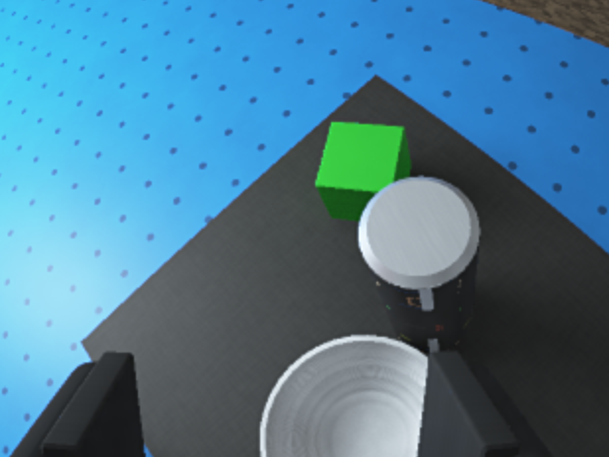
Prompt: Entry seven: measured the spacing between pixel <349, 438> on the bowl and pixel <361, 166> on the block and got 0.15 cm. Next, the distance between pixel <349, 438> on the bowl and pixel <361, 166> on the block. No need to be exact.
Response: Roughly 17 cm. The 0.15 cm figure must have the wrong number or unit.

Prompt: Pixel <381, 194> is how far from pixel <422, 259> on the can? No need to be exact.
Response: 4 cm

